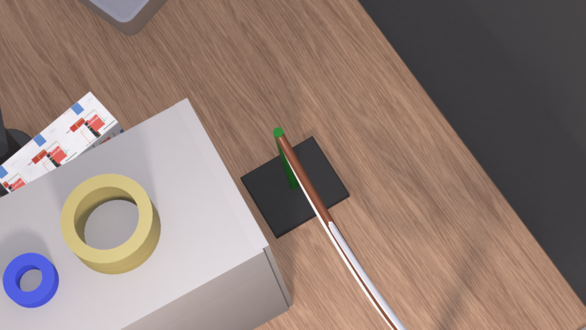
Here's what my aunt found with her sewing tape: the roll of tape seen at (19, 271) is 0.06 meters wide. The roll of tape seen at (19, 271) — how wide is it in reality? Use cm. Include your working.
Physical span ≈ 6.0 cm (from the question)
So the width is 6.0 cm.
